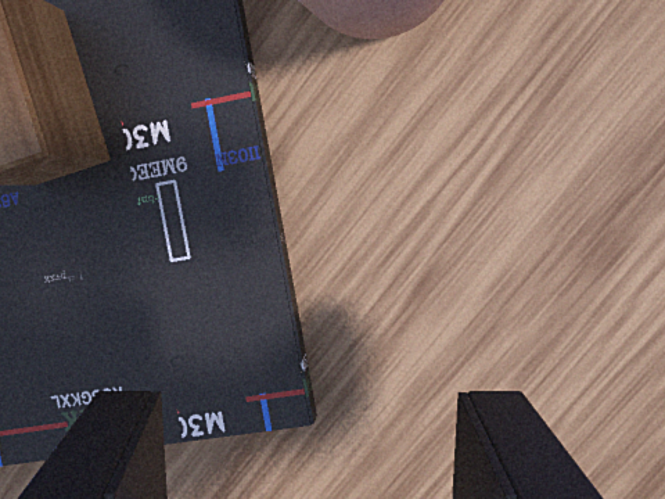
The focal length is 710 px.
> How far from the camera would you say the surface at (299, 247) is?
About 9.1 inches
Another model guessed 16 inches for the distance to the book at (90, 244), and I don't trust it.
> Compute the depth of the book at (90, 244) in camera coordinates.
About 8.9 inches
